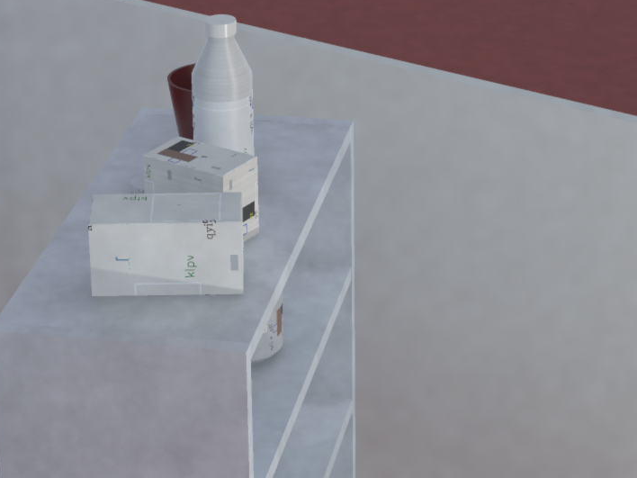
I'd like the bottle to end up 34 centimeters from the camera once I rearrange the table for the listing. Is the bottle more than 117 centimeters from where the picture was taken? Yes.
